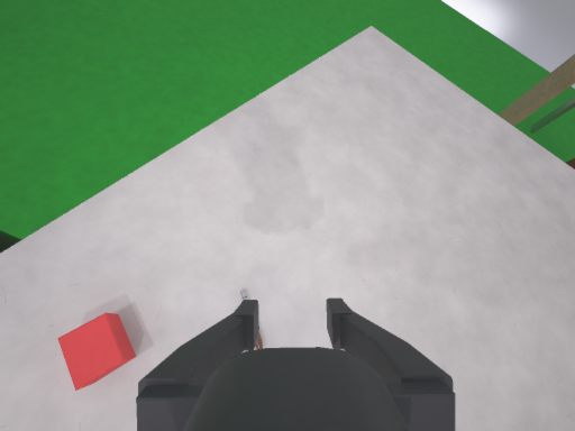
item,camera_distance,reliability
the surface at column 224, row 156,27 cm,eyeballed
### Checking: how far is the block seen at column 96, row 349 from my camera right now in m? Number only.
0.232

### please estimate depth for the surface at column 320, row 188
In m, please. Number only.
0.409

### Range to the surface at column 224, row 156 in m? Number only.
0.393

